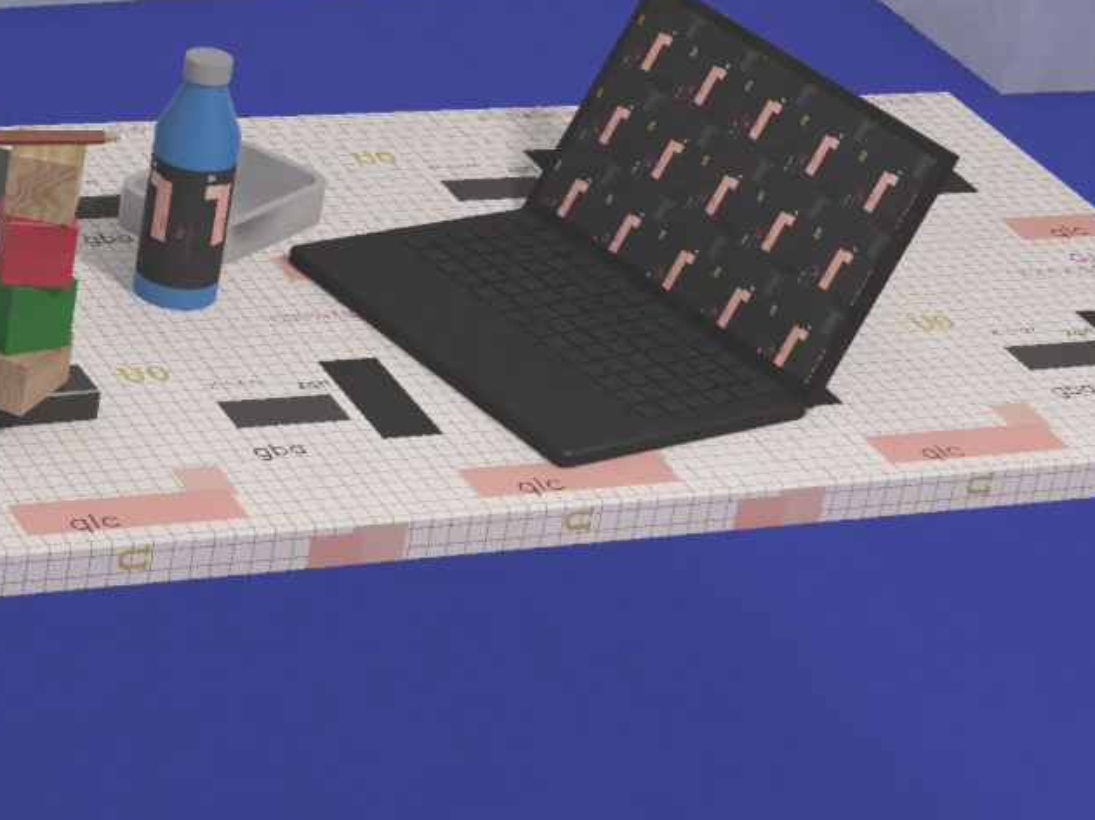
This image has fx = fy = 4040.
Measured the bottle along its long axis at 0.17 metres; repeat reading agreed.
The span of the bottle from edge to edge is 0.05 metres.
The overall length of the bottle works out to 0.17 metres.
